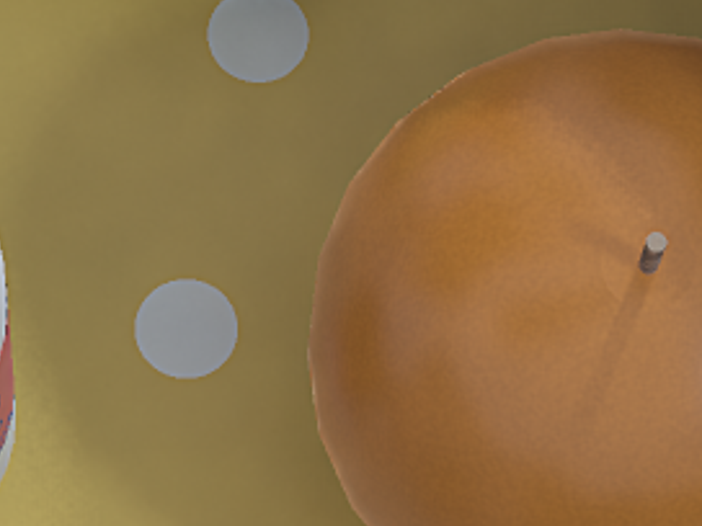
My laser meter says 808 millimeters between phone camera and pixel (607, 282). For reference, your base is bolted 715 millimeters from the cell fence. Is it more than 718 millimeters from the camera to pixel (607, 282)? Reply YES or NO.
YES
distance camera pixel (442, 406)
around 815 millimeters
